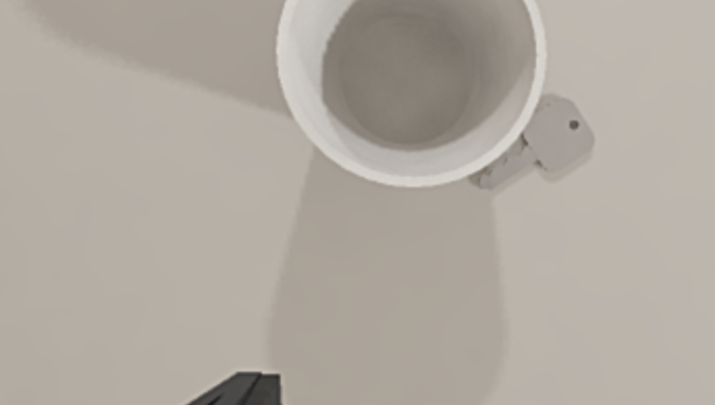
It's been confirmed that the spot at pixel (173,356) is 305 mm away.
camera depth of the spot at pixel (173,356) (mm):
305
